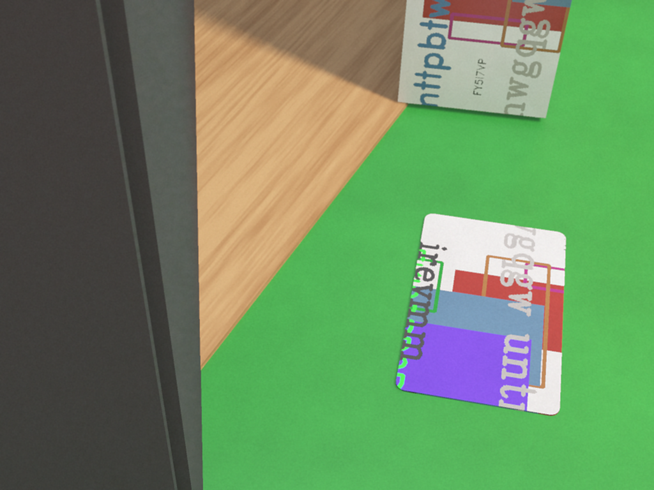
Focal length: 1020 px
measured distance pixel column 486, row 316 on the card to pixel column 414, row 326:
26 mm
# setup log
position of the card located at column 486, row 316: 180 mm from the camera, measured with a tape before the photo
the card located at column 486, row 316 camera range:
180 mm
